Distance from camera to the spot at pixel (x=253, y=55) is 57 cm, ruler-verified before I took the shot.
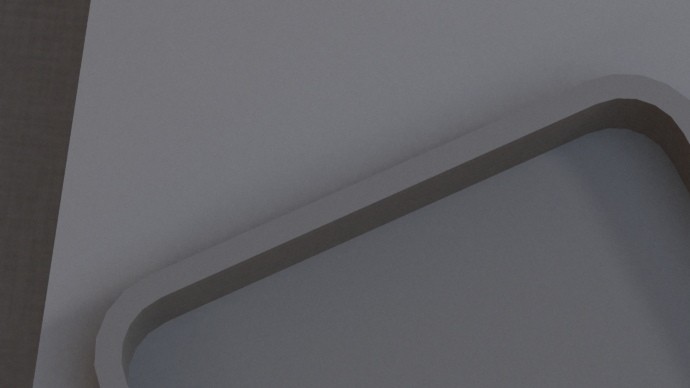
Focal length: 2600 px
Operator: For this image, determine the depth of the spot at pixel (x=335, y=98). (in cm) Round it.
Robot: 57 cm
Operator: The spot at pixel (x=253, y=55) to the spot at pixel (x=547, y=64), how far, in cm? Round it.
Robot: 6 cm
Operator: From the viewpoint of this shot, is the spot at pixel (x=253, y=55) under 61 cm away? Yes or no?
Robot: yes
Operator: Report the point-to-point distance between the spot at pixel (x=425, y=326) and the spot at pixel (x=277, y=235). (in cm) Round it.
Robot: 4 cm
